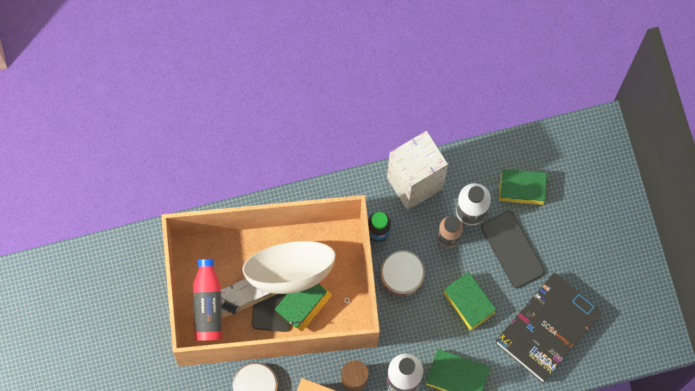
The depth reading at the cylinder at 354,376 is 4.15 metres.
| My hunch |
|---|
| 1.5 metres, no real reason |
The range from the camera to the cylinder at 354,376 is 4.15 metres.
